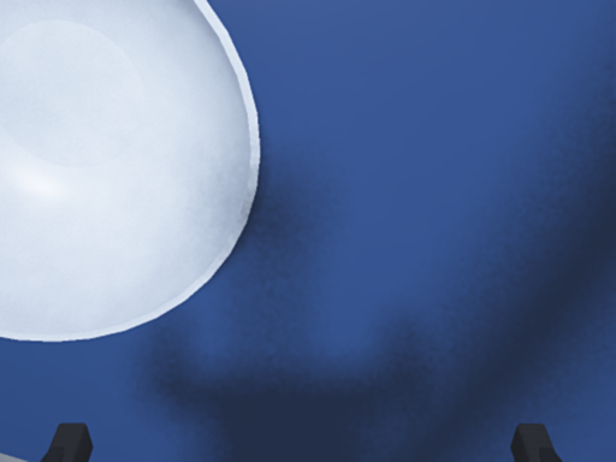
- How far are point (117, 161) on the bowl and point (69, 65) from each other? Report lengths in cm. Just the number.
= 4.4
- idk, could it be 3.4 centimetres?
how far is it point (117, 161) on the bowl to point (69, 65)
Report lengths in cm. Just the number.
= 4.4
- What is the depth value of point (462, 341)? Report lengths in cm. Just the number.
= 33.7
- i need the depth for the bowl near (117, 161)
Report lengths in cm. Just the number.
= 26.6
